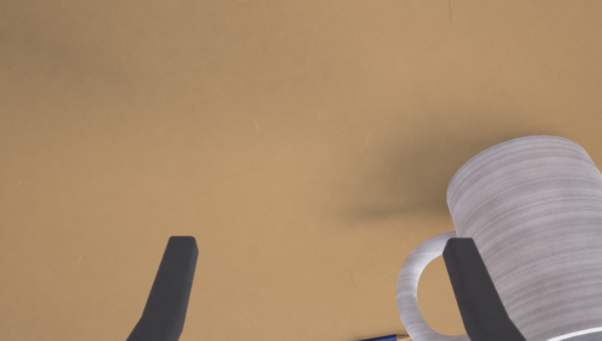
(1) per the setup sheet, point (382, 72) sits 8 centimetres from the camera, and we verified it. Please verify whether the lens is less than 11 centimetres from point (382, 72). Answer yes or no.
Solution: yes
